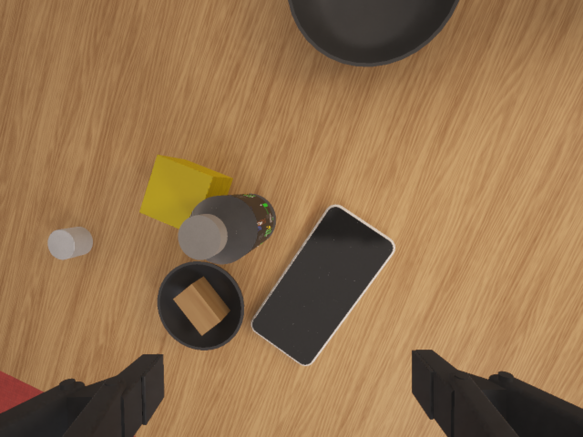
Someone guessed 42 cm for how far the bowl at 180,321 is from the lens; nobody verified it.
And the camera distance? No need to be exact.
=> 35 cm
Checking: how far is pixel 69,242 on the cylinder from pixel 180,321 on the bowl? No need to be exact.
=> 14 cm
